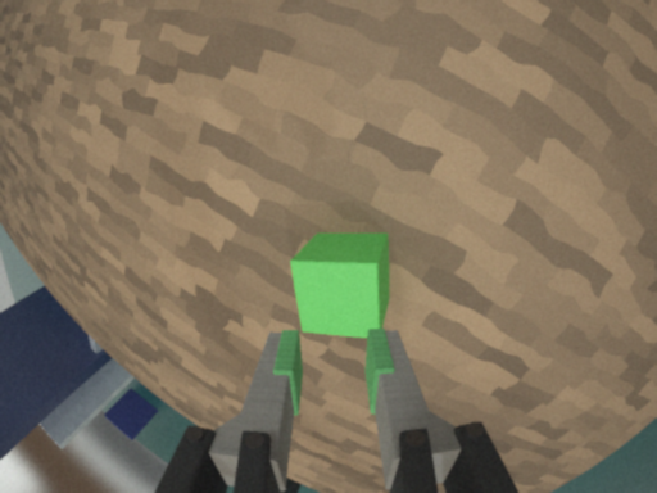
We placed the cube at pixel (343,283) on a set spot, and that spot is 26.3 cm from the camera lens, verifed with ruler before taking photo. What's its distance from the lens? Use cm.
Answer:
26.3 cm
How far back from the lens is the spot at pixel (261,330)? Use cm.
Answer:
approx. 42.2 cm
